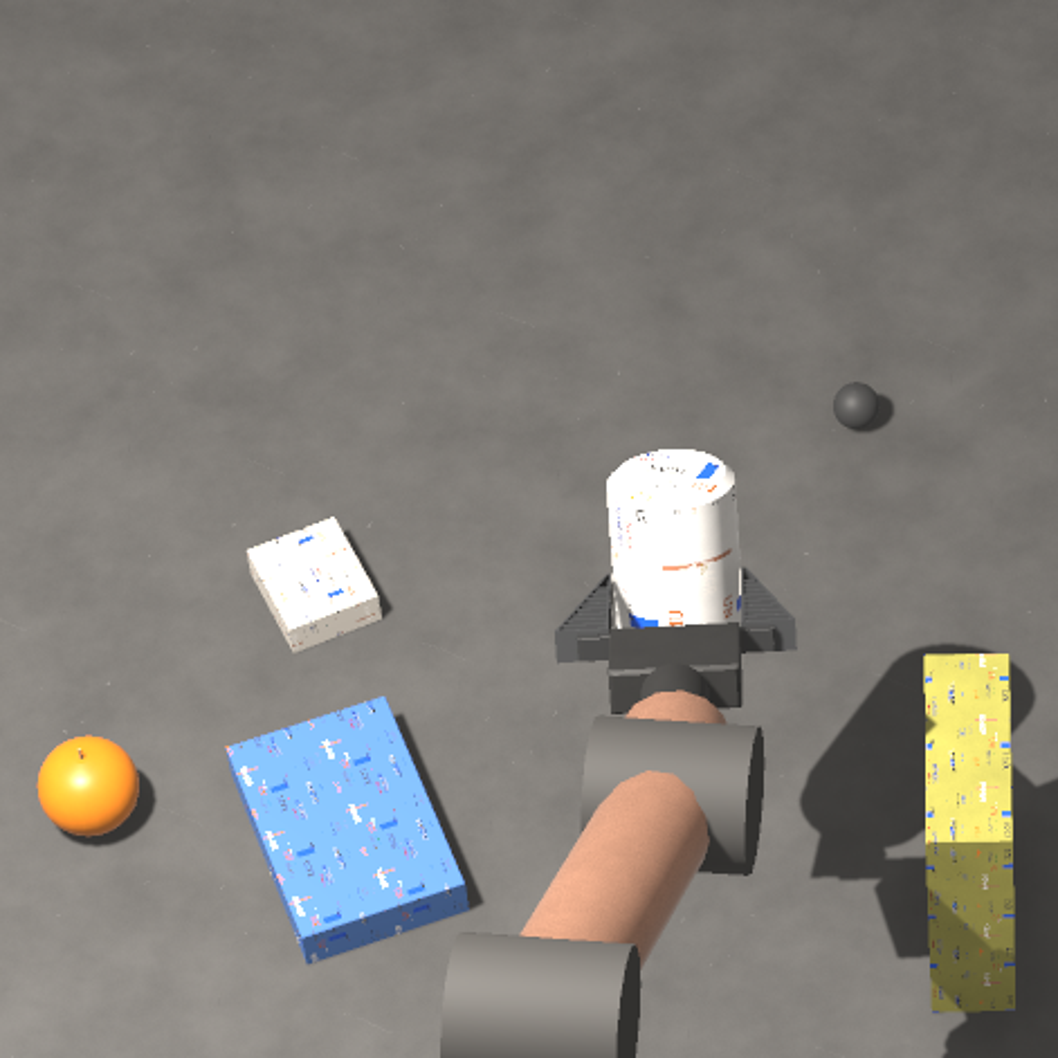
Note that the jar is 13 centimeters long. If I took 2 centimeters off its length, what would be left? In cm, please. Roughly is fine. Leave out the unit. 11
